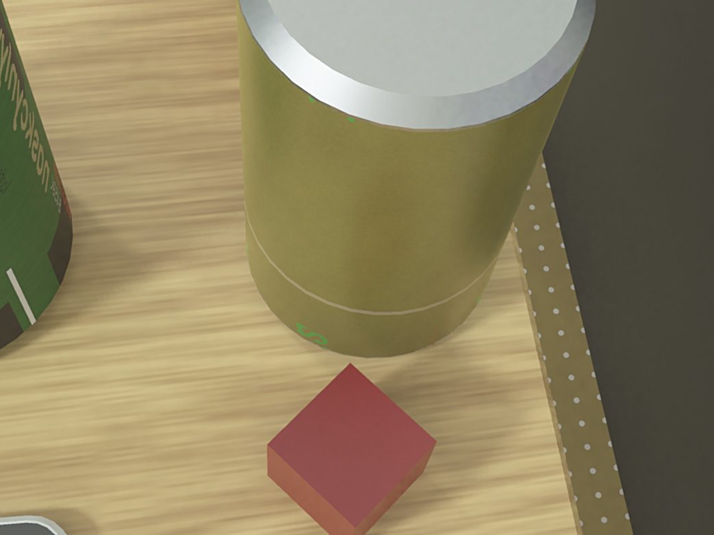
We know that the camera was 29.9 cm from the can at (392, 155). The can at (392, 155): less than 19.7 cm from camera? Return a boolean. False
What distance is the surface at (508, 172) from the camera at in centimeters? 32.5 cm.
